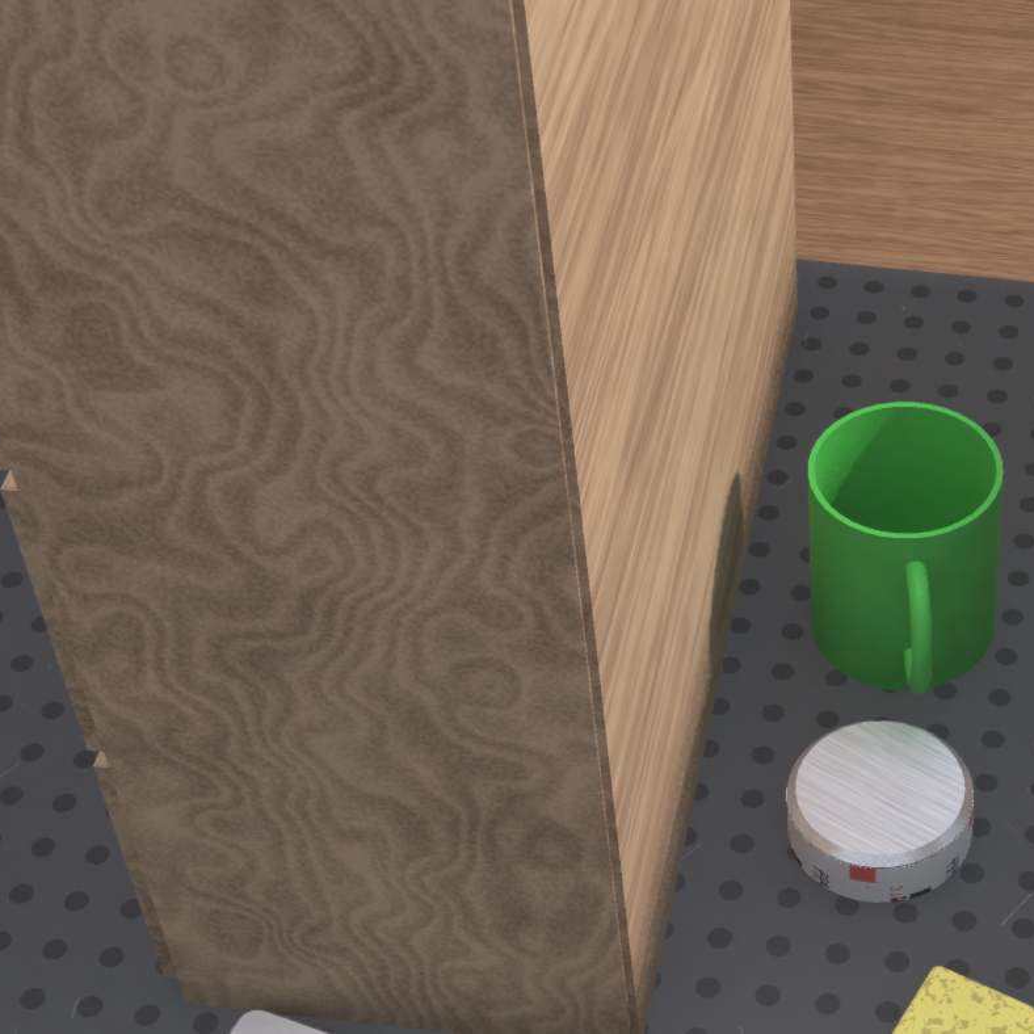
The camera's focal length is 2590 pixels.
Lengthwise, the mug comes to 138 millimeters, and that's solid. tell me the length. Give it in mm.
Using the given value, 138 millimeters.
